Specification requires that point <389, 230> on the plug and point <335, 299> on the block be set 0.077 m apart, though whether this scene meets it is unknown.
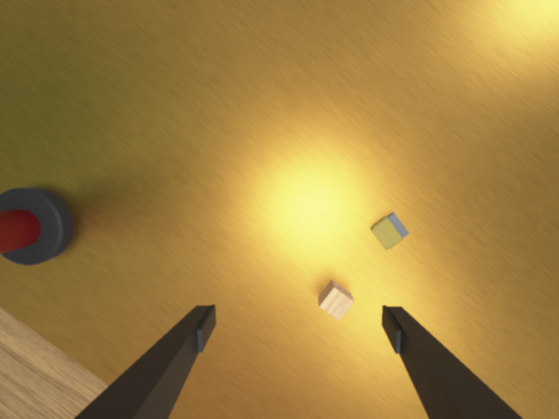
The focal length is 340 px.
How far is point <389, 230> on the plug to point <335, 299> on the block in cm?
9.8
